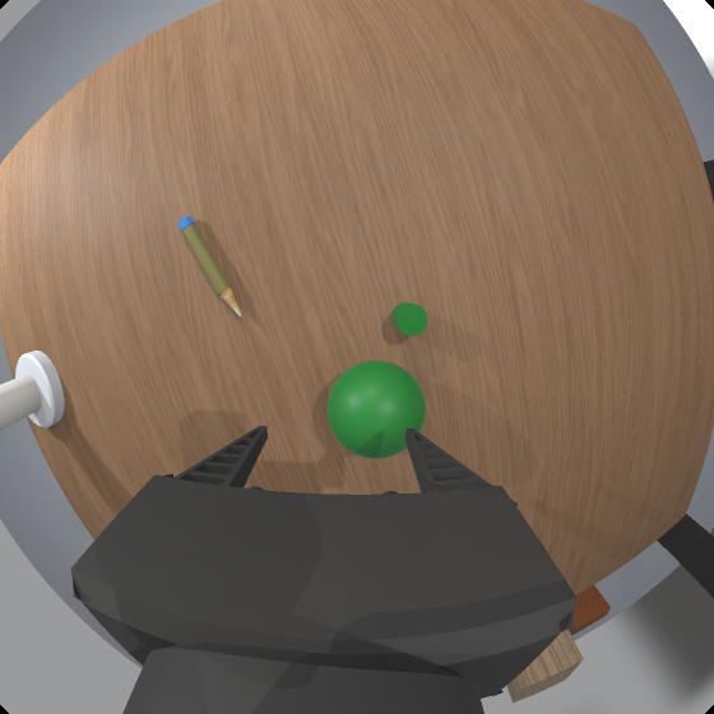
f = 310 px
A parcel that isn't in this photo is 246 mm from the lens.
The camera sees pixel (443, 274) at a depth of 222 mm.
